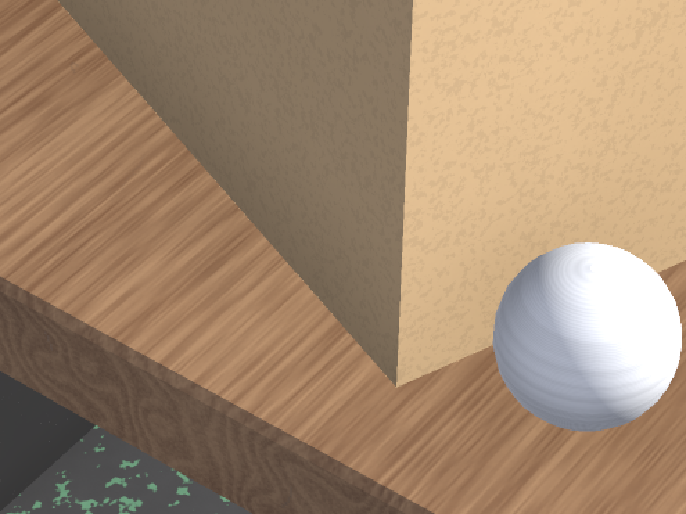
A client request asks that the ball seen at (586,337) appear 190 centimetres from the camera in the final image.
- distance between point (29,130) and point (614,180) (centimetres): 14
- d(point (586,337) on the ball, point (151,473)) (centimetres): 108
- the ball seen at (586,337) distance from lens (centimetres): 48
